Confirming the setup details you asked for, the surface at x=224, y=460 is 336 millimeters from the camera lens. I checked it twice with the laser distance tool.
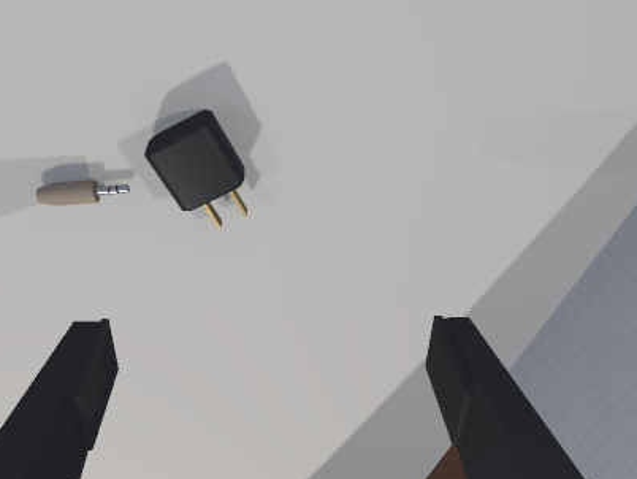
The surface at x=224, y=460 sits 336 millimeters from the camera.
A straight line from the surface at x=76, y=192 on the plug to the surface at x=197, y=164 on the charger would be 55 millimeters long.
